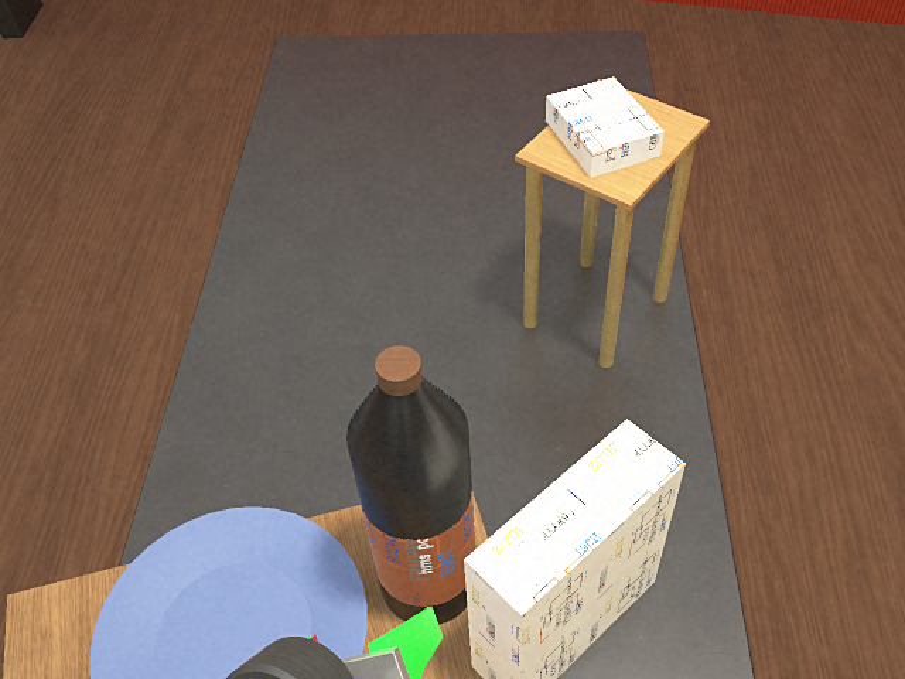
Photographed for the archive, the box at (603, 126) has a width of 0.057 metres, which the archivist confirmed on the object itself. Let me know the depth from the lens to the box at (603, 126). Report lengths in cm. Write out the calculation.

True size ≈ 5.7 cm (given)
Edges: (561, 139), (644, 113)
Apparent size = √((644 − 561)² + (139 − 113)²) = 87 px
Focal length ≈ 930 px
Distance from the camera = focal length × true size ÷ apparent size = 930 × 5.7 ÷ 87 = 60.9 cm
